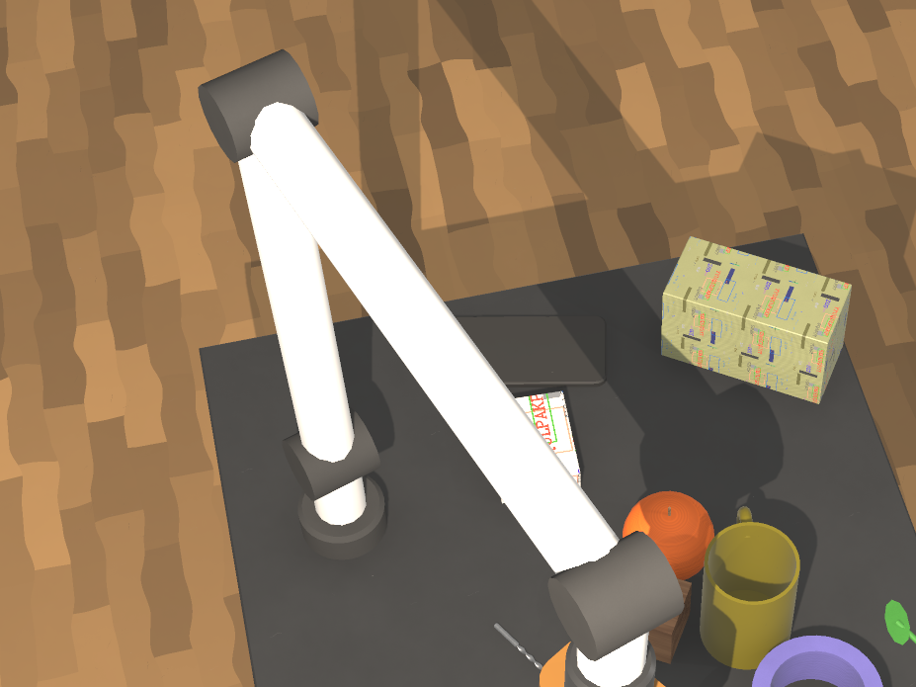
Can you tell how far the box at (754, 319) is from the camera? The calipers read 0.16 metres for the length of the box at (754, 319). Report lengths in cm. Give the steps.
True span ≈ 16.0 cm (as stated)
Edges: (664, 290), (842, 346)
Span in pixels = √((842 - 664)² + (346 - 290)²) = 187 px
Focal length ≈ 2180 px
Distance from the camera = focal length · true span / span in pixels = 2180 · 16.0 / 187 = 186.5 cm
